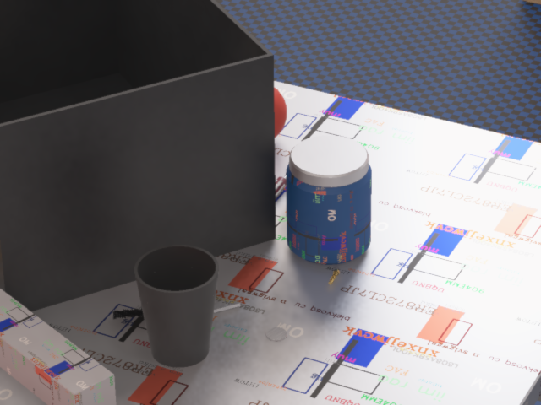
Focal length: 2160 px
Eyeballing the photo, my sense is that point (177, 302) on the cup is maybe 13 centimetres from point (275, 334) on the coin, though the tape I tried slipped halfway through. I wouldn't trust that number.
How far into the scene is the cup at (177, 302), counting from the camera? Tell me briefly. 202 centimetres, roughly.
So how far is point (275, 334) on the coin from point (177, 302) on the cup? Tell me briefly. Around 14 centimetres.
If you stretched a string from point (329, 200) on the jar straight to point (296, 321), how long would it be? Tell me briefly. Approximately 13 centimetres.
